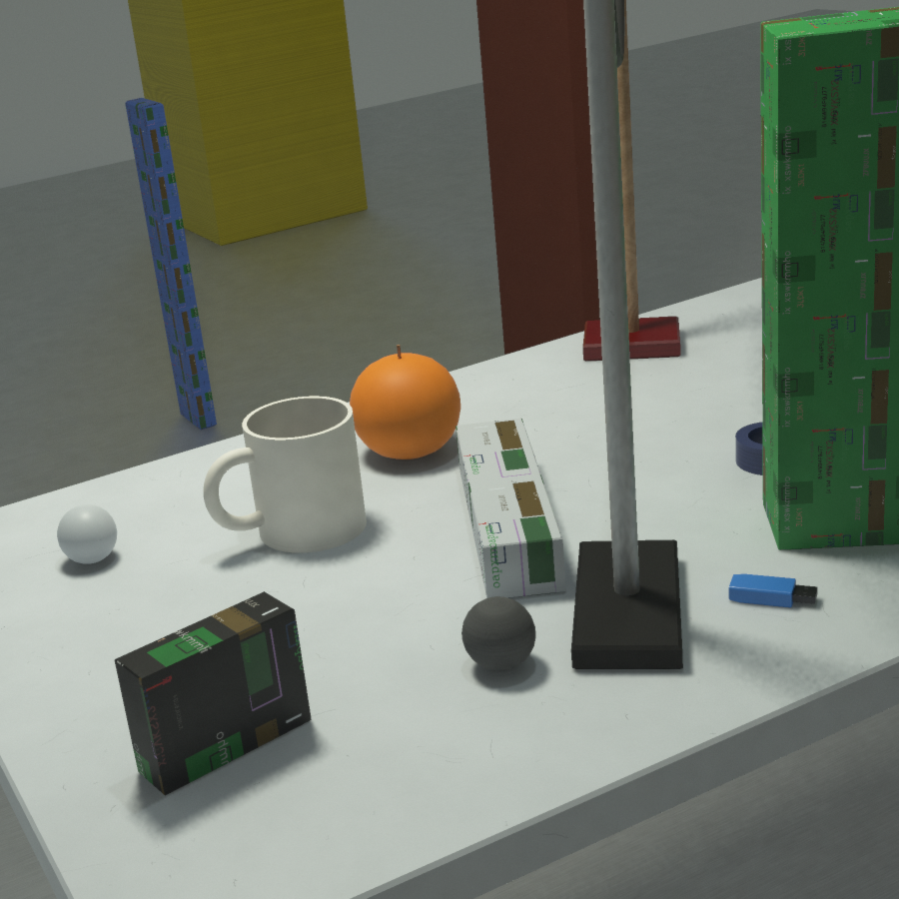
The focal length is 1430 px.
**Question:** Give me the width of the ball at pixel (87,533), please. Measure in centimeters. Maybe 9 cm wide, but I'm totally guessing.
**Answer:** 3.8

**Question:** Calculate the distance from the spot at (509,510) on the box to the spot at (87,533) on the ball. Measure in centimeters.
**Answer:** 27.6

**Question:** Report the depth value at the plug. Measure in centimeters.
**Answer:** 79.8

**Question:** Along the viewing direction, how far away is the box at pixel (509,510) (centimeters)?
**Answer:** 87.1

